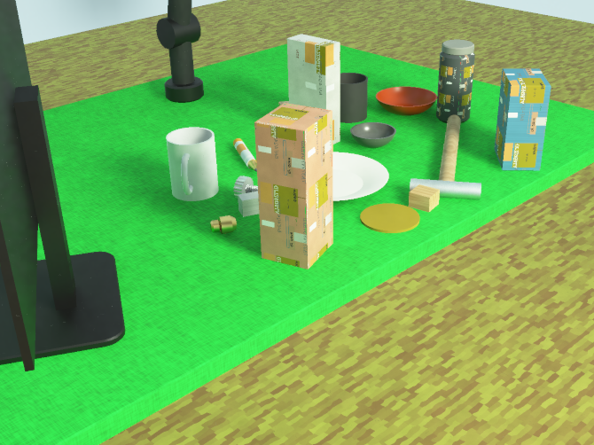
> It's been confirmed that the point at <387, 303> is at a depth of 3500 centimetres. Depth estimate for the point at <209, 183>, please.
approx. 128.2 centimetres
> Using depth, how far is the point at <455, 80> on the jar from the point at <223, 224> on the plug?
approx. 59 centimetres
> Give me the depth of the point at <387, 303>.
3500 centimetres can't be right. It looks like about 265.2 centimetres.
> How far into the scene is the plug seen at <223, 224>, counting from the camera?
approx. 116.9 centimetres
